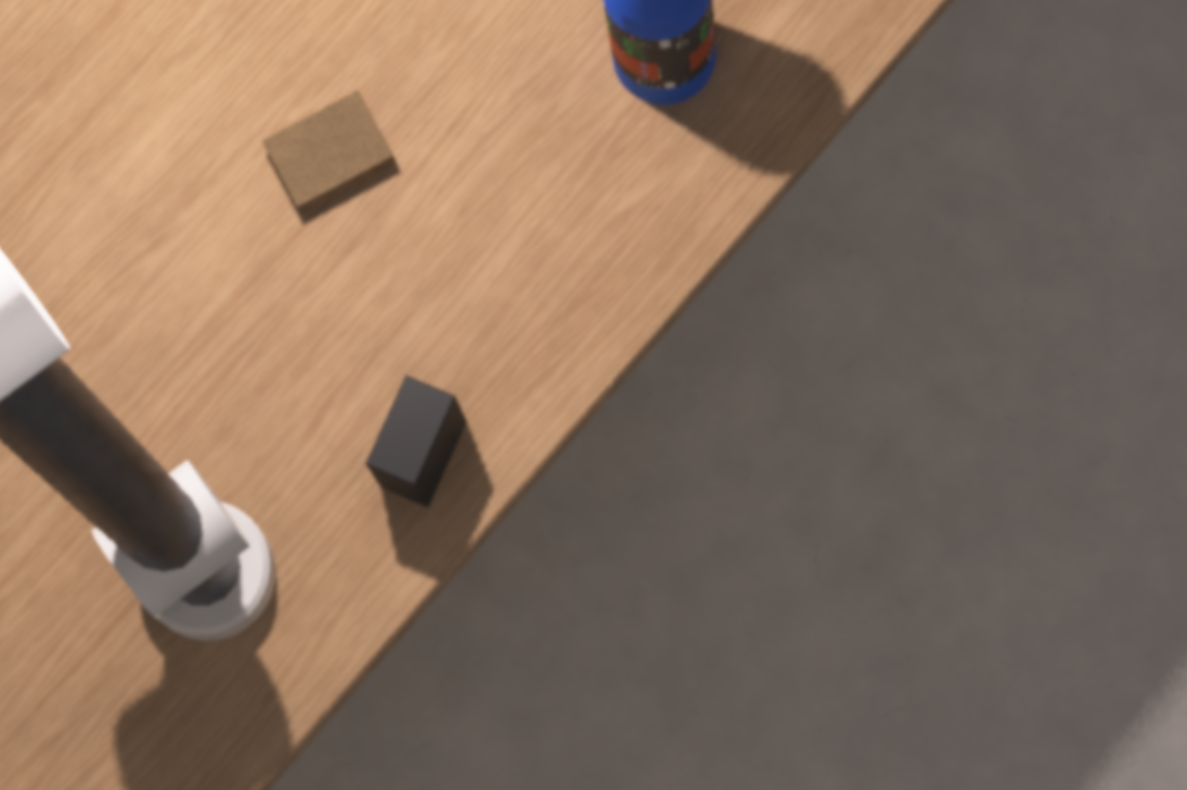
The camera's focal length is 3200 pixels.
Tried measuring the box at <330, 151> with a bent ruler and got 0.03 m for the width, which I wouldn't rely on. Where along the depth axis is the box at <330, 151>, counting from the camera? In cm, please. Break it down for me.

Physical size ≈ 8.0 cm
Edge pixels: (281, 178), (378, 126)
Apparent size = √((378 - 281)² + (178 - 126)²) = 110 px
Distance = focal length × physical size / apparent size = 3200 × 8.0 / 110 = 232.7 cm
